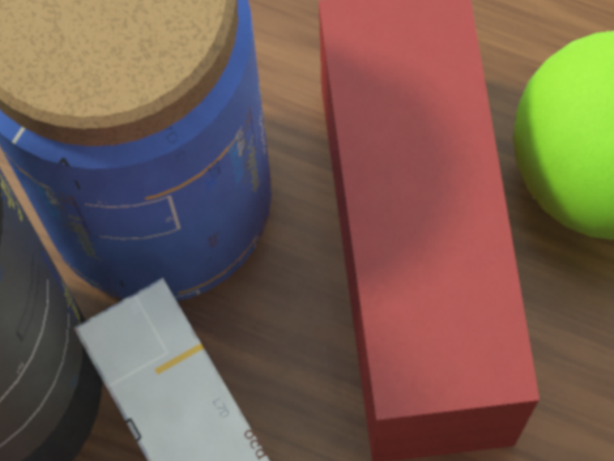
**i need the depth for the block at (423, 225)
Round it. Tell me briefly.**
Roughly 17 inches.

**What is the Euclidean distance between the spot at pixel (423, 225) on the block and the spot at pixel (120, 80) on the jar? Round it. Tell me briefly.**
I get 4 inches.

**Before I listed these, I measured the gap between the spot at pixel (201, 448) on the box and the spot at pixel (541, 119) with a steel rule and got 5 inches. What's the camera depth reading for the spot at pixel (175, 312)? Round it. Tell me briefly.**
The depth is 15 inches.

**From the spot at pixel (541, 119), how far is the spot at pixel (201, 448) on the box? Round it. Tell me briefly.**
It comes to 5 inches.

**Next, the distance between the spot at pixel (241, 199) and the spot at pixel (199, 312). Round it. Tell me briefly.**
2 inches

